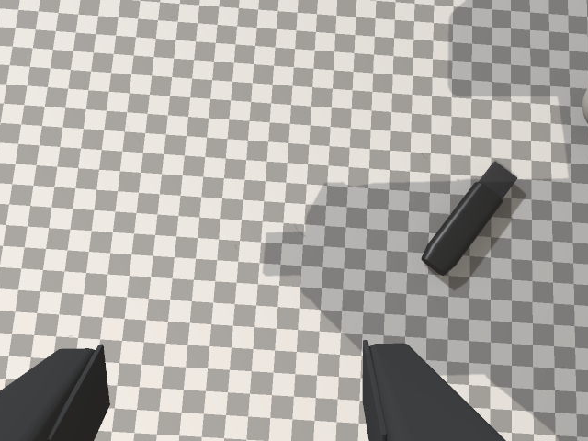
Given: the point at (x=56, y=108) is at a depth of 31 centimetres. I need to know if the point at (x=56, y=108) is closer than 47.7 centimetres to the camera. yes
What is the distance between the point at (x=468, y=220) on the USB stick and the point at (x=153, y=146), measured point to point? ~13.8 centimetres
